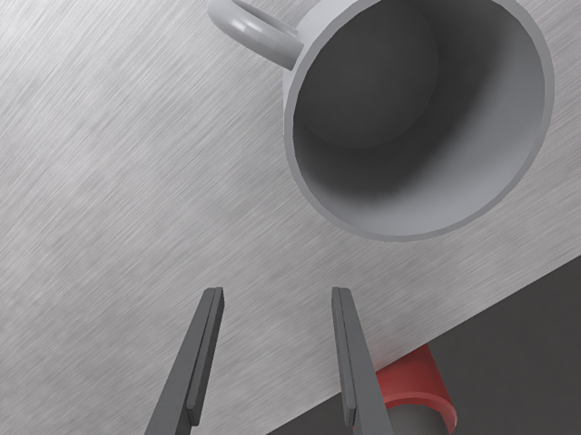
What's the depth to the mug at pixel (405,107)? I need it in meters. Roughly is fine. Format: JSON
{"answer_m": 0.22}
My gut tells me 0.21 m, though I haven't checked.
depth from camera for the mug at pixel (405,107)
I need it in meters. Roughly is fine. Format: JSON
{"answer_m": 0.22}
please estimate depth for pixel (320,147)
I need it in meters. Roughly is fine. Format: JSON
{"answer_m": 0.21}
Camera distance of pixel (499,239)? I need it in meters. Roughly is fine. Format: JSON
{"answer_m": 0.27}
